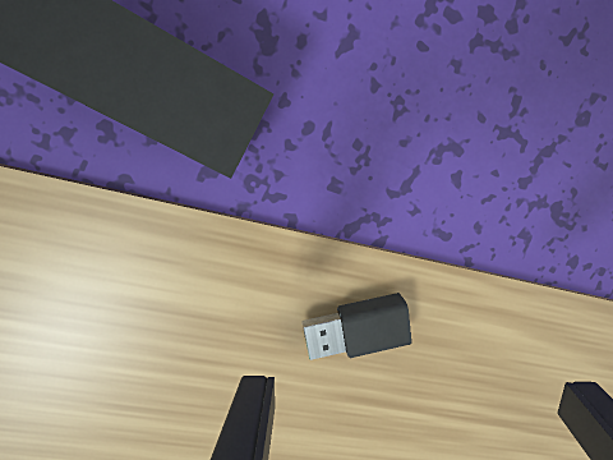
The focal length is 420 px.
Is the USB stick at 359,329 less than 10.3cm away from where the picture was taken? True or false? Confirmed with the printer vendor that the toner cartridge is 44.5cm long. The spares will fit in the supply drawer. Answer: false
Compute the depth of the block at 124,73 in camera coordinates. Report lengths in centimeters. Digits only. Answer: 8.6
